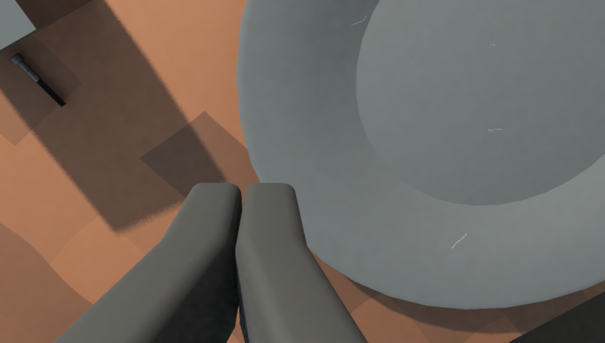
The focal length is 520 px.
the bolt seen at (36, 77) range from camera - 19.5 centimetres
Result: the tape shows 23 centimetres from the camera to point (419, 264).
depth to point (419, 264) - 23 centimetres
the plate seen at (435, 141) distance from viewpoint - 21.5 centimetres
